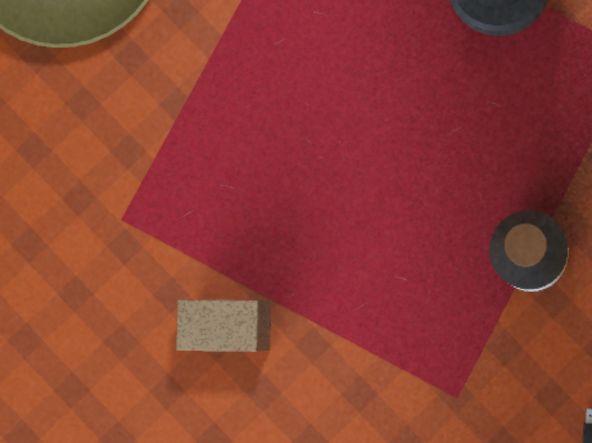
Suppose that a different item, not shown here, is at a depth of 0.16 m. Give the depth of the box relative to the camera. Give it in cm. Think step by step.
True span ≈ 3.9 cm
Endpoints: (223, 349), (224, 301)
Span in pixels = sqrt((224 - 223)^2 + (349 - 301)^2) = 48 px
Focal length ≈ 1850 px
Distance from the camera = focal length * true span / span in pixels = 1850 * 3.9 / 48 = 150.3 cm
